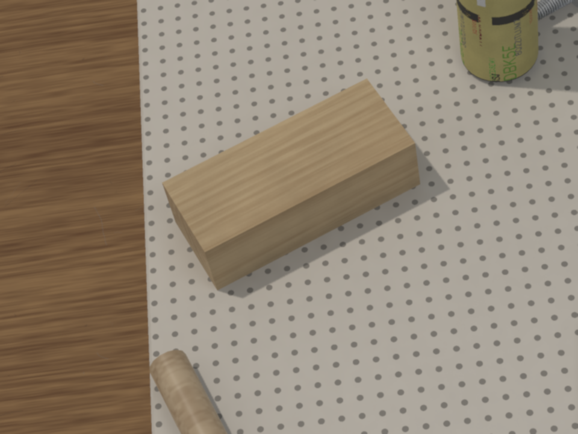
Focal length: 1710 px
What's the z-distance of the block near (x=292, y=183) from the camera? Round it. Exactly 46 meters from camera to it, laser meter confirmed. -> I think there's been a mix-up: it looks like 1.08 meters, not 46 meters.
